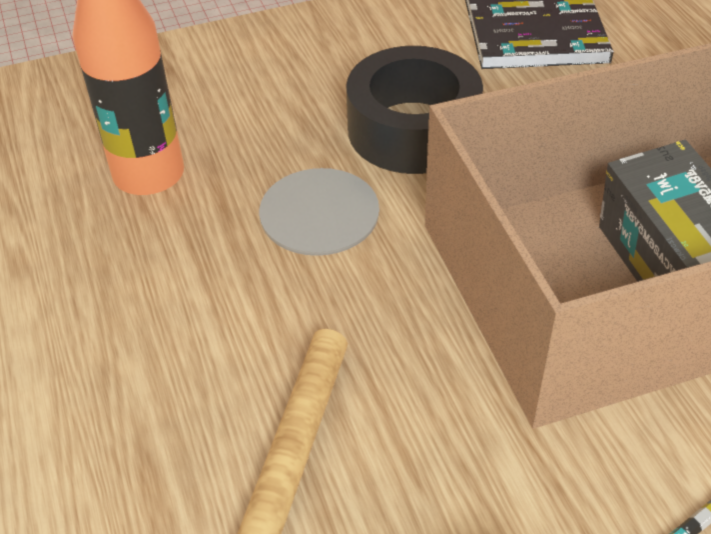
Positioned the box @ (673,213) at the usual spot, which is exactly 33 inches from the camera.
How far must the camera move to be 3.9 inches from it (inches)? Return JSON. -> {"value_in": 29.1}
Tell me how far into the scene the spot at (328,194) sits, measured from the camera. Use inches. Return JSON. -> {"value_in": 39}
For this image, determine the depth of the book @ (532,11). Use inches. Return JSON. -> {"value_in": 46.7}
